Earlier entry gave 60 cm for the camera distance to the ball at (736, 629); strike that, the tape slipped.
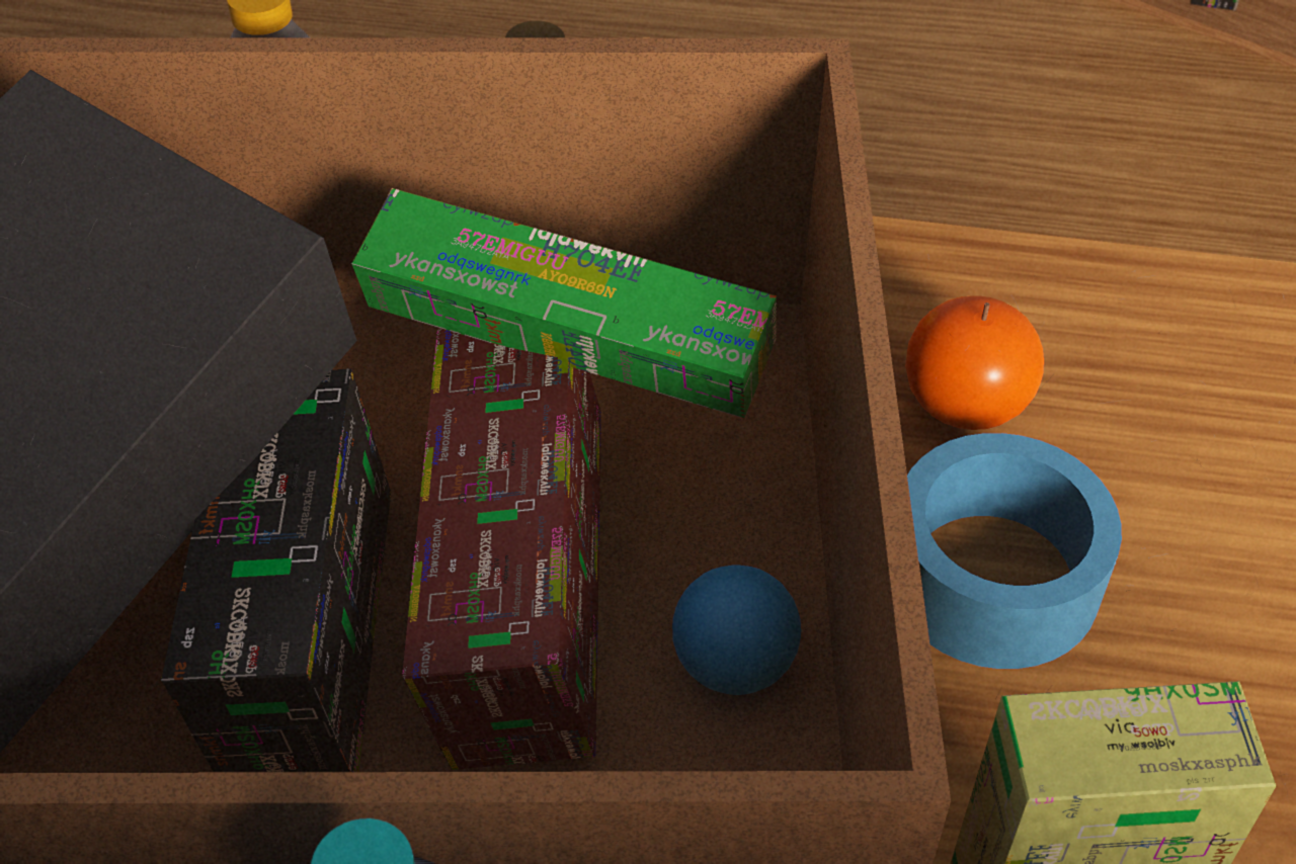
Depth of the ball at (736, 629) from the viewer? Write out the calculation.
Physical size ~ 5.5 cm
Edge pixels: (672, 630), (800, 630)
Size in pixels = 800 - 672 = 128 px
Focal length ~ 1710 px
Depth = focal length * physical size / size in pixels = 1710 * 5.5 / 128 = 73.5 cm
